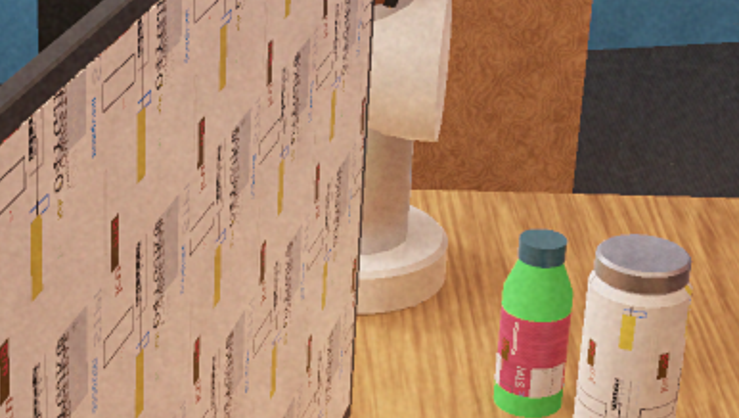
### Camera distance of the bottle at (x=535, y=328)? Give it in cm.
123 cm.

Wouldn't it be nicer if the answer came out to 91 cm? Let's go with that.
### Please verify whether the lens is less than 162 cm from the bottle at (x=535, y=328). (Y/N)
Y.

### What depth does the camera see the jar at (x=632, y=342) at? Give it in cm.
114 cm.

